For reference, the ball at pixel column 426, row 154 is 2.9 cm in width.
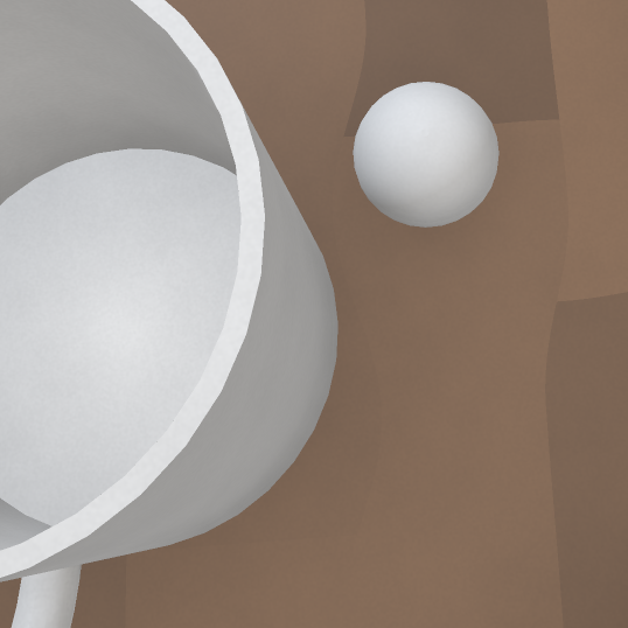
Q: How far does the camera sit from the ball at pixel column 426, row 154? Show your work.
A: Physical span = 2.9 cm (given)
Edges: (354, 154), (497, 154)
Apparent span = 497 - 354 = 143 px
Focal length: about 1120 px
Distance from the camera = focal length * physical span / apparent span = 1120 * 2.9 / 143 = 22.7 cm
